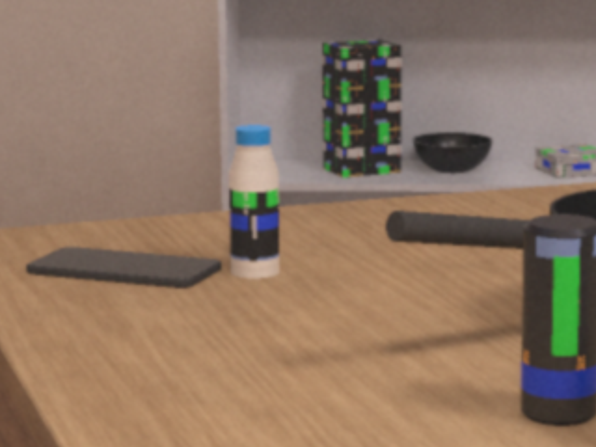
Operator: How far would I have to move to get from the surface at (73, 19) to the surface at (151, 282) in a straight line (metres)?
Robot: about 2.55m
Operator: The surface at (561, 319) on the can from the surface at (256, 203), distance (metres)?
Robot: about 0.45m
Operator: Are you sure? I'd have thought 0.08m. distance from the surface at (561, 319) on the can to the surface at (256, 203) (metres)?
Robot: about 0.45m
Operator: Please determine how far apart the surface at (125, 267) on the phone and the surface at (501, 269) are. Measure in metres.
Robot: about 0.33m
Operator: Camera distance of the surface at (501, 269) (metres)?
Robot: about 1.66m
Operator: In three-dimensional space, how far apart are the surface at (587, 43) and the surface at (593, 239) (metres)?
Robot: about 1.44m
